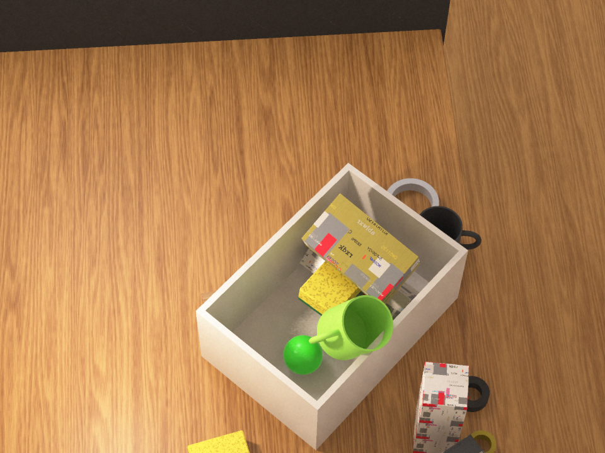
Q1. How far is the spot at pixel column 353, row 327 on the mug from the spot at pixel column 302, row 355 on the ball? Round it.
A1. approx. 0.1 metres

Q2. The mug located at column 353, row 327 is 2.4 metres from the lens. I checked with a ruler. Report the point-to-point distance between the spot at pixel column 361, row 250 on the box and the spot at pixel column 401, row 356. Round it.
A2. approx. 0.2 metres

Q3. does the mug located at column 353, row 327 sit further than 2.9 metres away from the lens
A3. nope

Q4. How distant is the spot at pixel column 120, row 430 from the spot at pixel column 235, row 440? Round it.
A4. approx. 0.2 metres

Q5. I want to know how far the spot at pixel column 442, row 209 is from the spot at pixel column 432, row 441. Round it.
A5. approx. 0.4 metres

